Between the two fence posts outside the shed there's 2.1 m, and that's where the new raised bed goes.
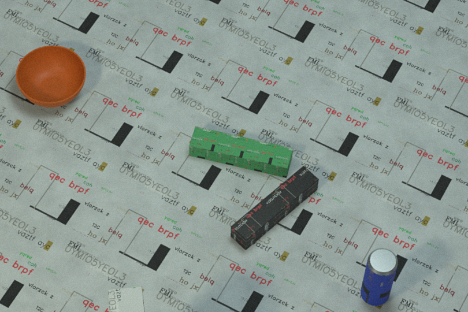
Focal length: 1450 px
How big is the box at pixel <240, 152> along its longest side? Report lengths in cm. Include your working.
Depth ≈ 275.6 cm
Endpoints: (191, 140), (290, 163)
Size in pixels = sqrt((290 - 191)^2 + (163 - 140)^2) = 102 px
Physical size = depth * size in pixels / focal length = 275.6 * 102 / 1450 = 19.4 cm
